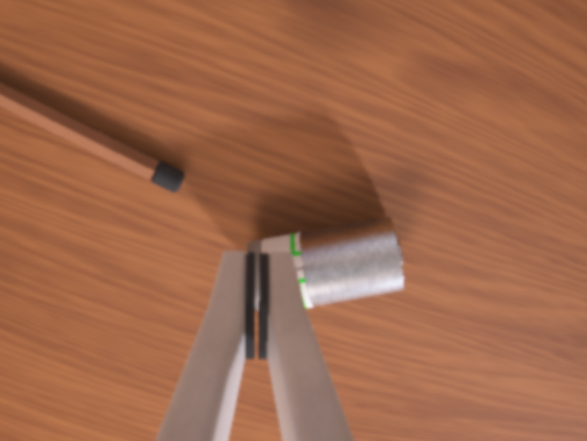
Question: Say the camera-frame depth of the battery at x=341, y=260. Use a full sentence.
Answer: Along the camera's viewing axis, the battery at x=341, y=260 is 6.9 in out.

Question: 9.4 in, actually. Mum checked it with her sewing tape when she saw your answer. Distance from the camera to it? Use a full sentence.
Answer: The depth of the battery at x=341, y=260 is 9.4 in.

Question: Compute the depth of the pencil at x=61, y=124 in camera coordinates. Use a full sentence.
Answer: The distance from the camera to the pencil at x=61, y=124 is 8.7 in.

